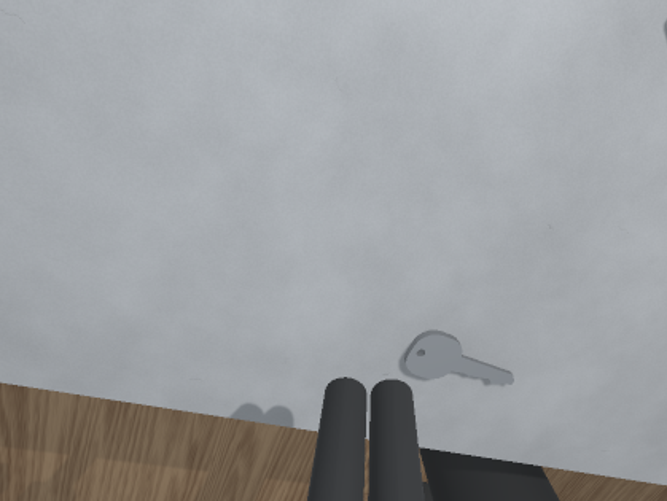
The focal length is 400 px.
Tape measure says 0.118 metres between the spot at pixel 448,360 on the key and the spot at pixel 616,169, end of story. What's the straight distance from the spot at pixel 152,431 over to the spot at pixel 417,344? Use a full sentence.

The segment joining the spot at pixel 152,431 and the spot at pixel 417,344 has a length of 1.295 metres.

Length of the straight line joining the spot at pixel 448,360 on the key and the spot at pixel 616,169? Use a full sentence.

Taking depth into account, the spot at pixel 448,360 on the key and the spot at pixel 616,169 are 0.118 metres apart.

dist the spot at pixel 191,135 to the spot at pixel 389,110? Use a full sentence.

Taking depth into account, the spot at pixel 191,135 and the spot at pixel 389,110 are 0.074 metres apart.

